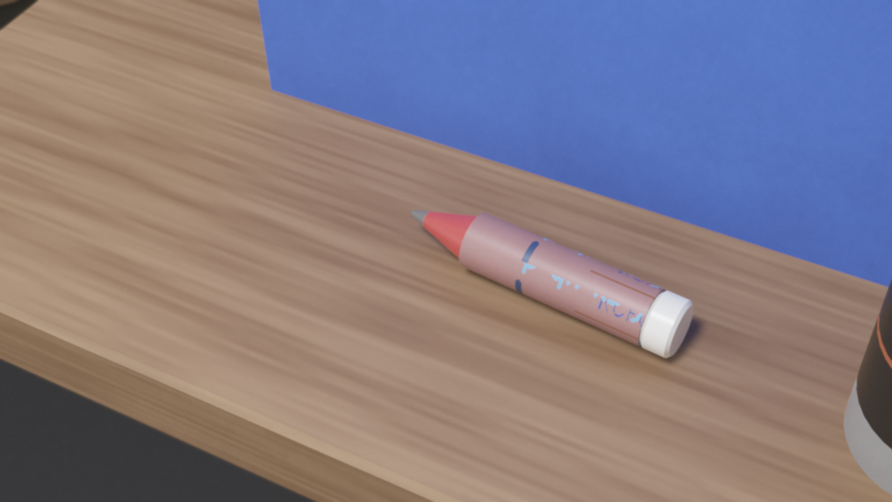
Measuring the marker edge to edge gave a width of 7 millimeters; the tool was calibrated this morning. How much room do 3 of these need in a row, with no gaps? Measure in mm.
21 millimeters
